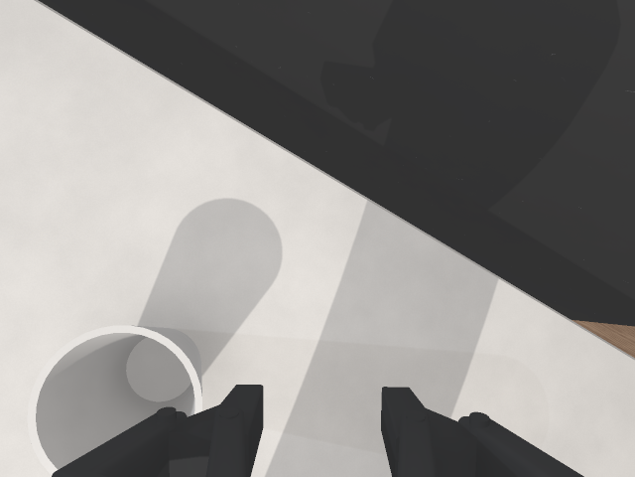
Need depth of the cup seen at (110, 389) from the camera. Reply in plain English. Relative to the camera, the cup seen at (110, 389) sits at a depth of 247 millimeters.
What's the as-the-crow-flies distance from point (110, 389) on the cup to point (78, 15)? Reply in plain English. Measured in 3D, the distance from point (110, 389) on the cup to point (78, 15) is 456 millimeters.
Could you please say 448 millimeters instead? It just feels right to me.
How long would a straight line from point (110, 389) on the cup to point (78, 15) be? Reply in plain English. A string stretched from point (110, 389) on the cup to point (78, 15) would measure 456 millimeters.
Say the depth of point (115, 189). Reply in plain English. Seen from the camera, point (115, 189) lies at a depth of 286 millimeters.
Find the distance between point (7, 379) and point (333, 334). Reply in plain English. In the real scene, point (7, 379) and point (333, 334) are separated by 196 millimeters, point to point.
